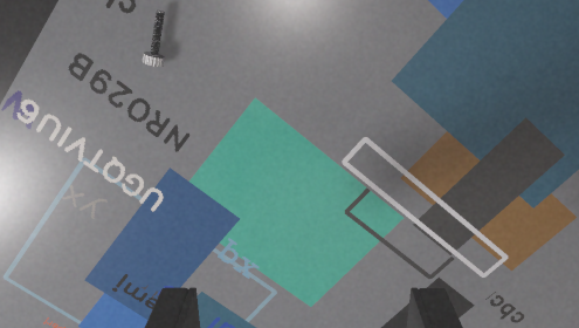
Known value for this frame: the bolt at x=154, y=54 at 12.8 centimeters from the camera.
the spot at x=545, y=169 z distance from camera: 13.6 centimeters
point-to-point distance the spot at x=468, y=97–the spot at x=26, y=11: 11.3 centimeters
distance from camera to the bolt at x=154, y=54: 12.8 centimeters
